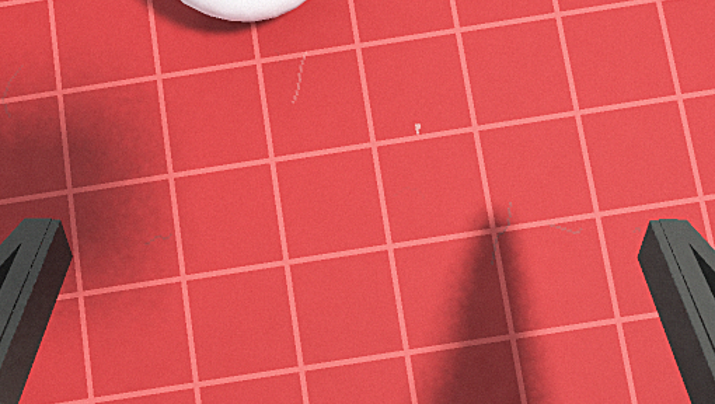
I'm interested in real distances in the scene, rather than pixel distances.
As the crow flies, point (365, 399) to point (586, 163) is 7 cm.
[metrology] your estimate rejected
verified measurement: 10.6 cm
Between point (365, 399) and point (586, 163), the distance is 10.6 cm.
